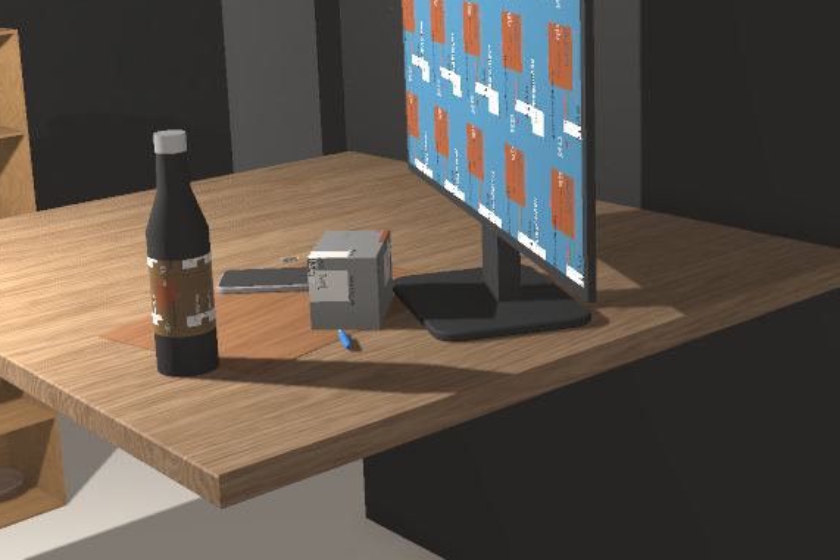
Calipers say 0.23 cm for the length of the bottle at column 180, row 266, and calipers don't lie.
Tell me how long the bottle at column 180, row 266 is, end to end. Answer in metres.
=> That 0.23 cm doesn't fit this picture. I'd estimate 0.23 metres.
